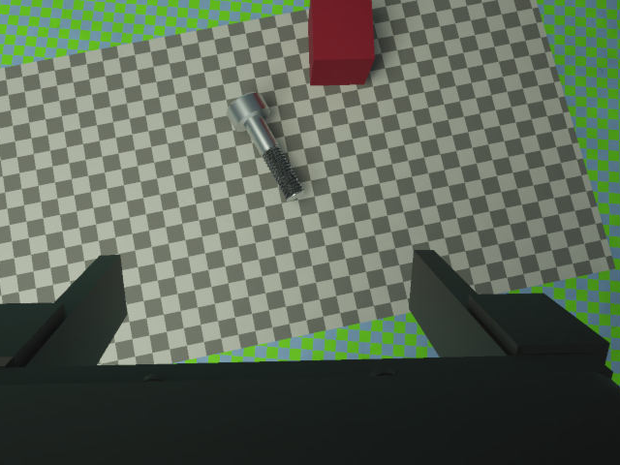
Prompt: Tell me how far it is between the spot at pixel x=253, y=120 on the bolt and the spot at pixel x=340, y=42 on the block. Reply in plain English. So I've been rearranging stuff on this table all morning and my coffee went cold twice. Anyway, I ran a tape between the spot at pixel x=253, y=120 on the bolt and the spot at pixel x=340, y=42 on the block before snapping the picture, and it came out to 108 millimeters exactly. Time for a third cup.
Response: Straight line: 108 millimeters.

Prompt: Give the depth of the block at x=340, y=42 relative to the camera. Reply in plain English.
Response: It's 436 millimeters away.

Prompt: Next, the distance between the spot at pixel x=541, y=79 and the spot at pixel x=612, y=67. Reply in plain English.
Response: I get 78 millimeters.

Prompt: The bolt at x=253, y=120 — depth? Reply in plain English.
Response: Depth: 448 millimeters.

